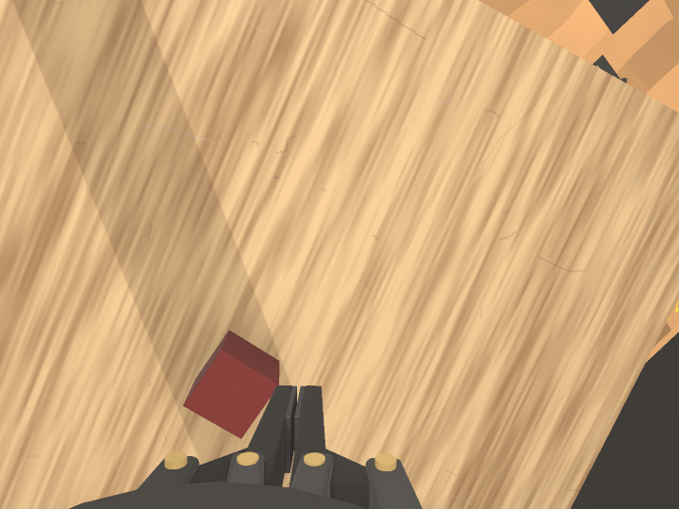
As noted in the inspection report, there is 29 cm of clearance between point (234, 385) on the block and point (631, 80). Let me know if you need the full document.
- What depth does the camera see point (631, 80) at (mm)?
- Depth: 276 millimetres.
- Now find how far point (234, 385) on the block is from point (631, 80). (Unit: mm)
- 290 millimetres
